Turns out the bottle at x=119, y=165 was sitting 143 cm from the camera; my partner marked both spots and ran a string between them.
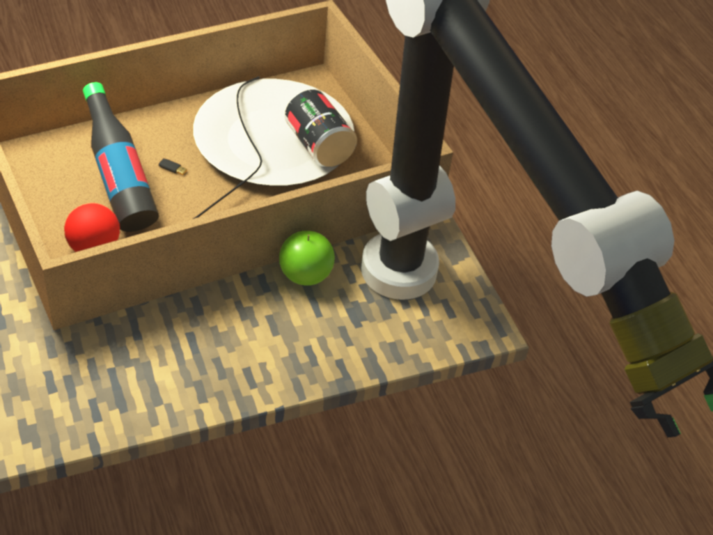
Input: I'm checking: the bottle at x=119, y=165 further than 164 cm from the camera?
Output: No
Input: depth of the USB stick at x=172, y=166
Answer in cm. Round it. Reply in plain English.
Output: The camera is 153 cm from the USB stick at x=172, y=166.
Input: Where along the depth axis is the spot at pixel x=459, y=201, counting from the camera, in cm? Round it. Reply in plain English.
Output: The camera is 240 cm from the spot at pixel x=459, y=201.
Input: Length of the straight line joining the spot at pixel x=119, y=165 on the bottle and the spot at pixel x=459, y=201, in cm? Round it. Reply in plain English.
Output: It comes to 110 cm.
